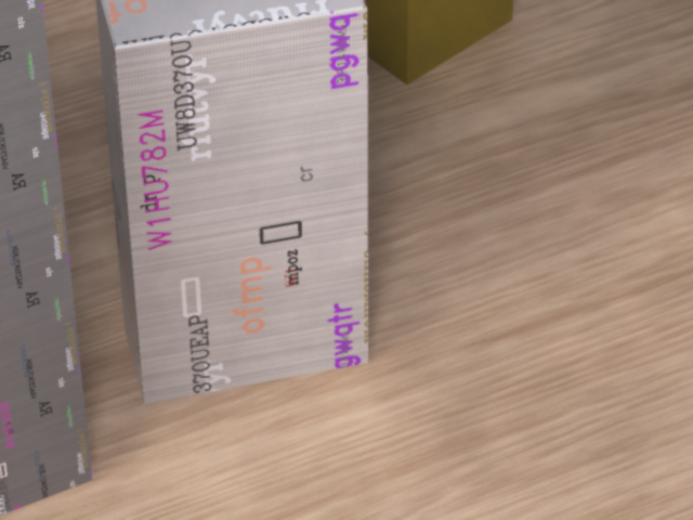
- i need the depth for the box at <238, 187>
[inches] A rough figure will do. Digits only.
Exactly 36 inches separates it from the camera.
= 36
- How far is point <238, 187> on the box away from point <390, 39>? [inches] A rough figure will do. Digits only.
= 7
